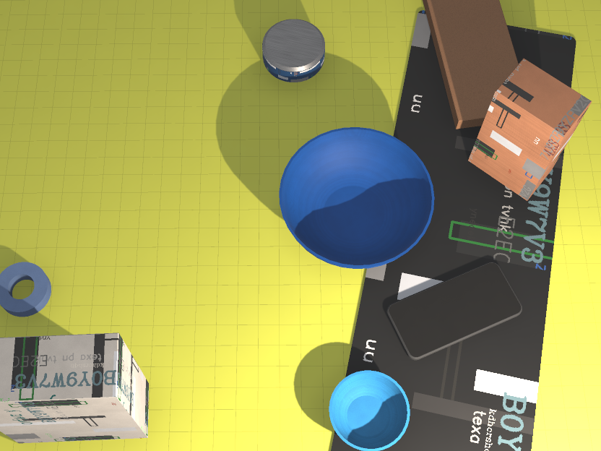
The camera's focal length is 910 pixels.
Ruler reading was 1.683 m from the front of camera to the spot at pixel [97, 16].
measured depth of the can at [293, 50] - 1.604 m.
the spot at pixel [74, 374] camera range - 1.135 m.
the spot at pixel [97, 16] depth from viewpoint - 1.683 m.
